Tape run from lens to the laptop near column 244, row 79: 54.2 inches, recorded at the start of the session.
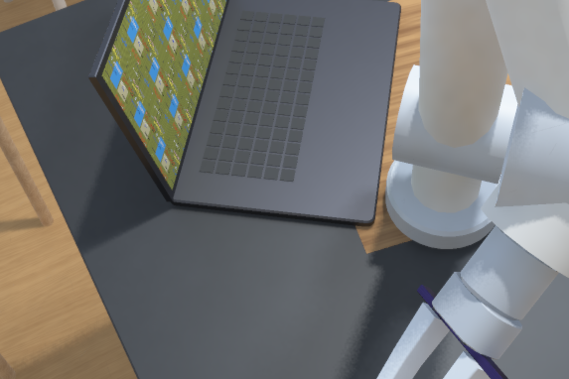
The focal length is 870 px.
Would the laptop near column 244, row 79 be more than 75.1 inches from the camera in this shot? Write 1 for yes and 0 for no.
0
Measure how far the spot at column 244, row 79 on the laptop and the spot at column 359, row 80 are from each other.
7.2 inches
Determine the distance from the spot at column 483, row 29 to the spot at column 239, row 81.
25.6 inches
